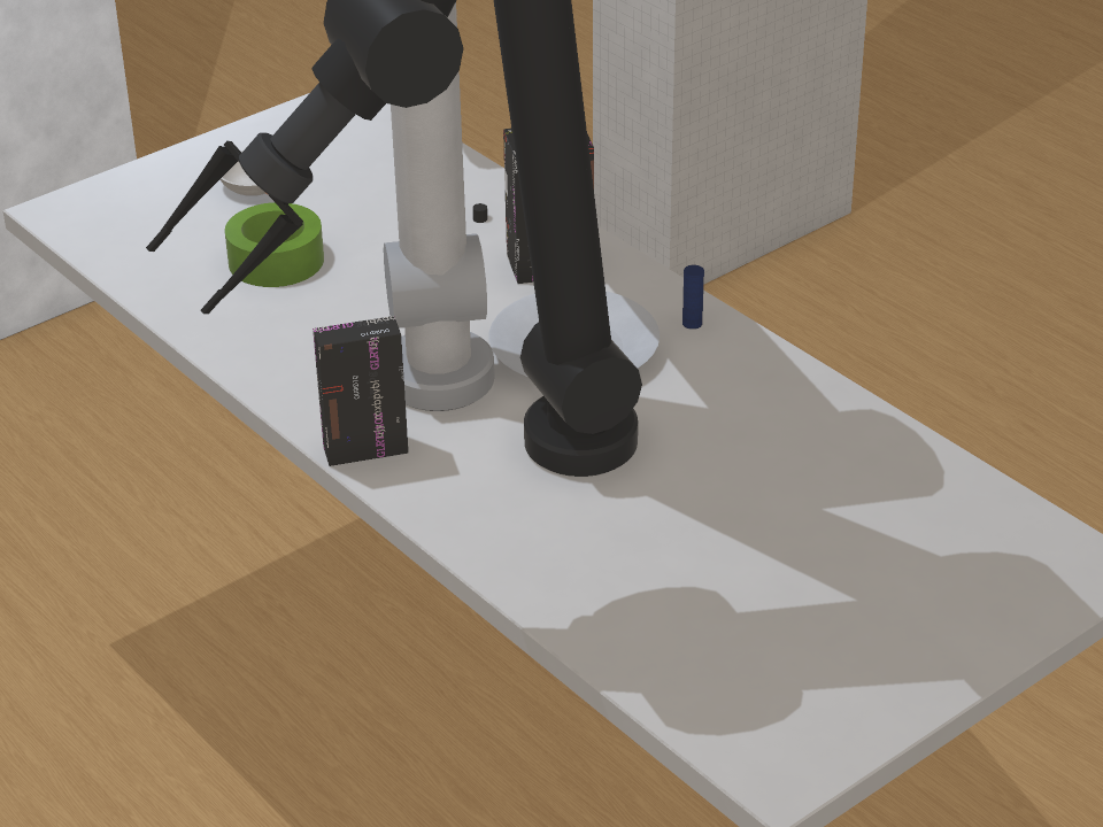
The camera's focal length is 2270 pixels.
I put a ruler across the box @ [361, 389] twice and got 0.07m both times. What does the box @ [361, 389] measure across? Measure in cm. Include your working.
Real size = 7.0 cm (your figure)
So the width is 7.0 cm.
